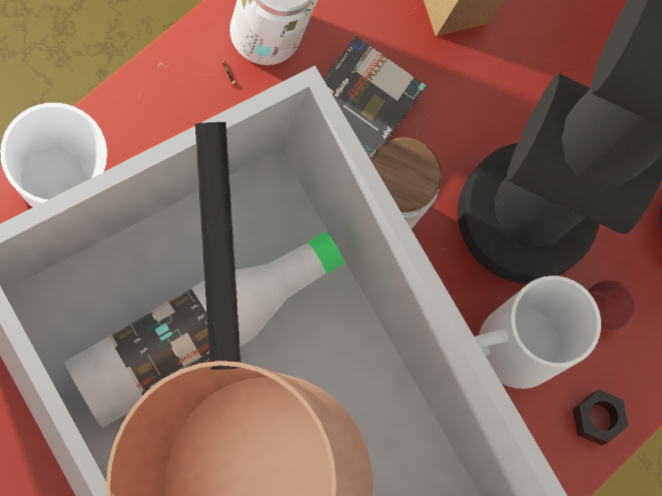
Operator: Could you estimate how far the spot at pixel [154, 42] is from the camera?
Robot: around 1.5 meters
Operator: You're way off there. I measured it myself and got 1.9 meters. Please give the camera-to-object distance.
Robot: 1.9 meters
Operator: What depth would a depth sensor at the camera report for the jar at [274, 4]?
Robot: around 1.76 meters
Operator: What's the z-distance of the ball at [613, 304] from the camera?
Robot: around 1.86 meters
